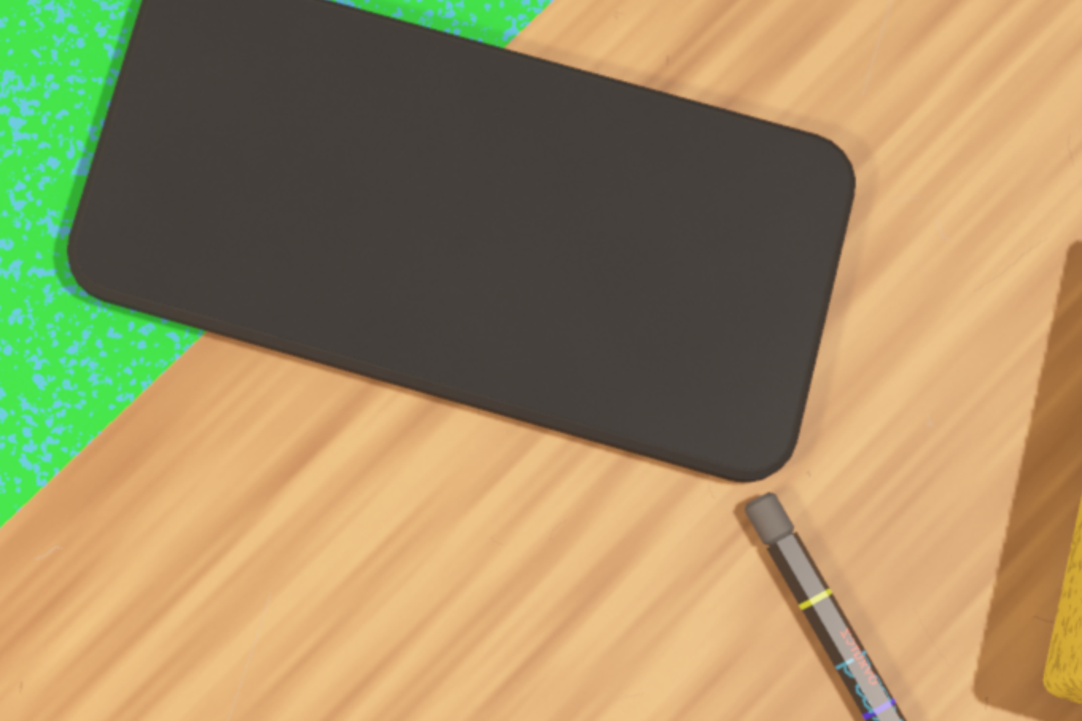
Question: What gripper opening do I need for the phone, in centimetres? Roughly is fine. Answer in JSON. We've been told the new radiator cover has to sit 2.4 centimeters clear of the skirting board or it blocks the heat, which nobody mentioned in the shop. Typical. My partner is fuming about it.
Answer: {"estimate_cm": 7}

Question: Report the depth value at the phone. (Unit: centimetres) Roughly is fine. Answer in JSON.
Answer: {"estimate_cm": 58}

